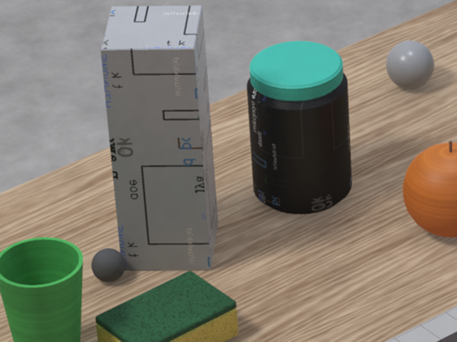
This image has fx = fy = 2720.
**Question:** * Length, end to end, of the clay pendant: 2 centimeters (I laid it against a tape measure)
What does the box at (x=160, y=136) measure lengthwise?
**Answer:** I make the box at (x=160, y=136) about 22 centimeters.

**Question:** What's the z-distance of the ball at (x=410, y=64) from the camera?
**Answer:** 238 centimeters.

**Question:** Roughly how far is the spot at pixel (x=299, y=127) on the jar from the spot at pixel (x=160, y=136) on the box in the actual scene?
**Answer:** Looks like 13 centimeters.

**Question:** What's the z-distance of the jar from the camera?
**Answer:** Around 219 centimeters.

